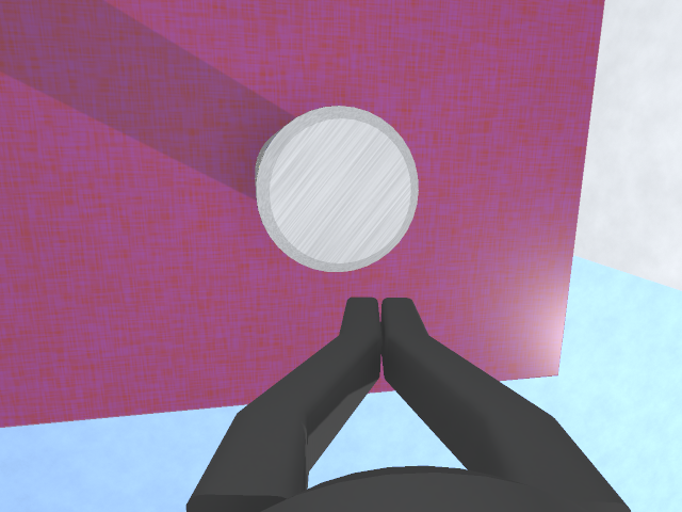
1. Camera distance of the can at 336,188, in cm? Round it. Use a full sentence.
The z-distance from the camera to the can at 336,188 is 14 cm.
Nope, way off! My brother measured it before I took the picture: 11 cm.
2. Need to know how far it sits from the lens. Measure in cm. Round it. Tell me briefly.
The scene depth at the can at 336,188 is 11 cm.
